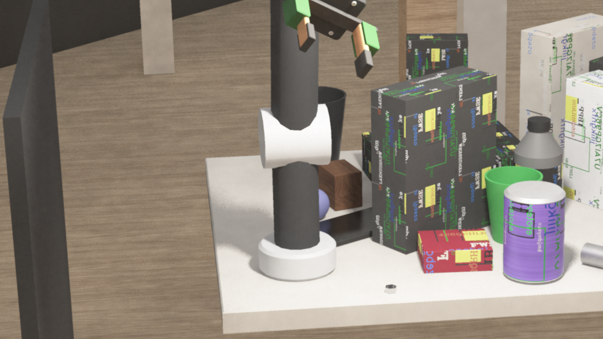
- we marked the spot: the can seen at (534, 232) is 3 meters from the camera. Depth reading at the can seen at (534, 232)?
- 3 meters
